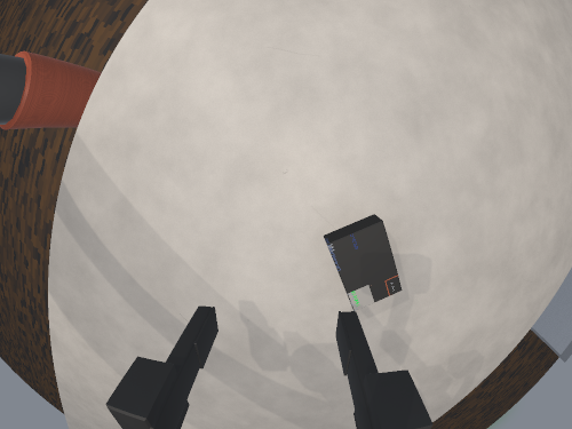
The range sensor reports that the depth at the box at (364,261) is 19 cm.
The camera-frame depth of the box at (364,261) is 19 cm.
